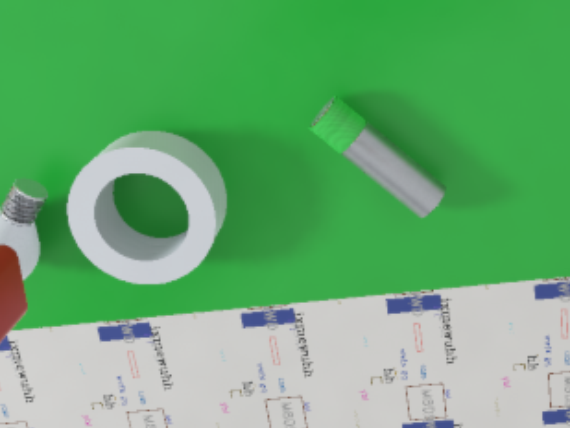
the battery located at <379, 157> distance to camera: 10.5 inches
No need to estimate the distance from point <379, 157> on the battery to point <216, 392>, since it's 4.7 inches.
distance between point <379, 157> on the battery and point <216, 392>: 4.7 inches
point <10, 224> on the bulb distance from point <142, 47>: 2.9 inches
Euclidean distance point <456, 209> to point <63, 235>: 5.6 inches
